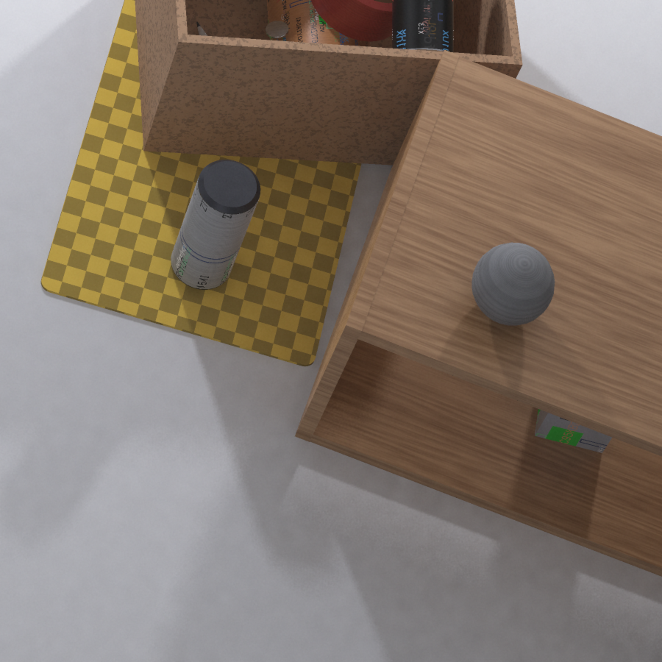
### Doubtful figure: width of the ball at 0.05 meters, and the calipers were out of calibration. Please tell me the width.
about 0.07 meters

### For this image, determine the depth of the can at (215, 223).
about 2.63 meters

